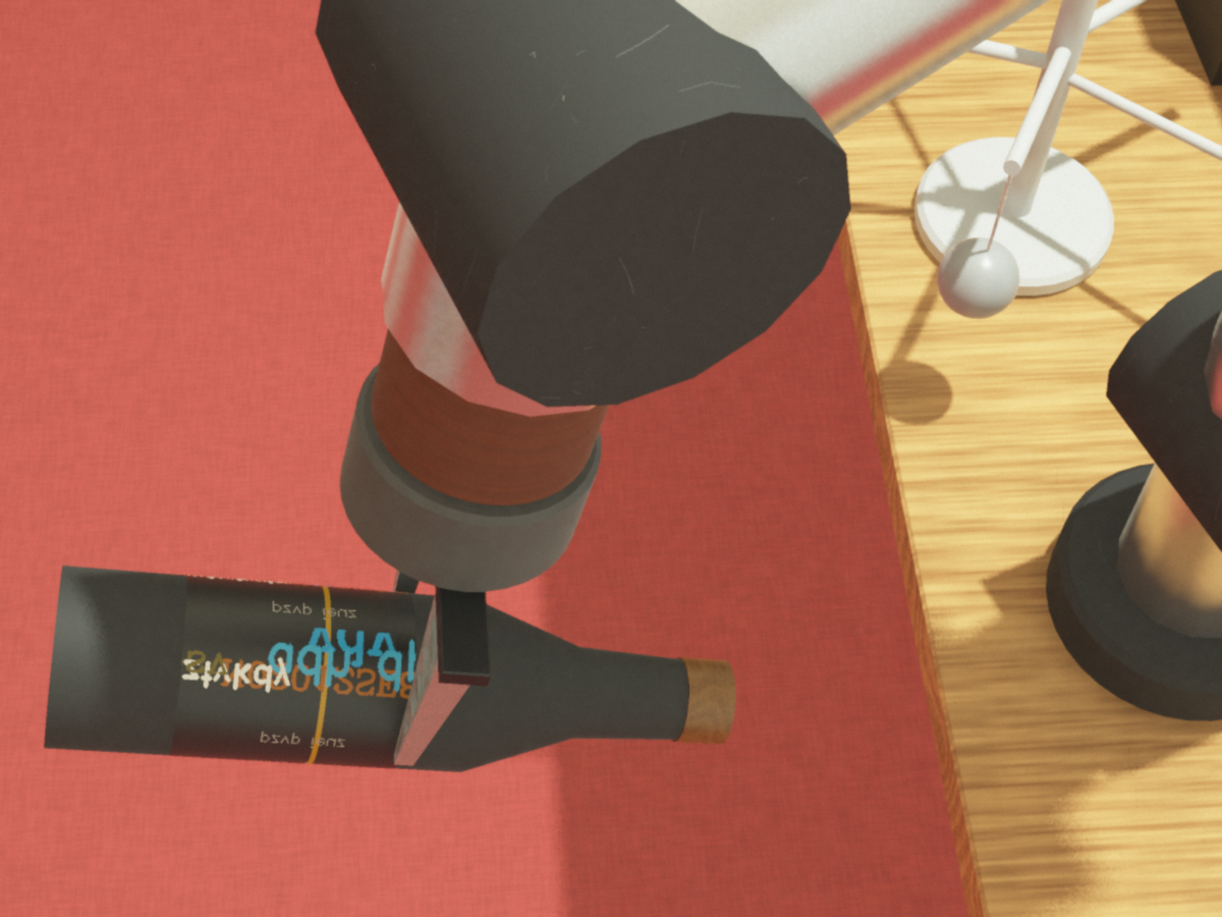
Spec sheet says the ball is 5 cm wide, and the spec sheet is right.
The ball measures 5 cm across.
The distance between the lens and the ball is 123 cm.
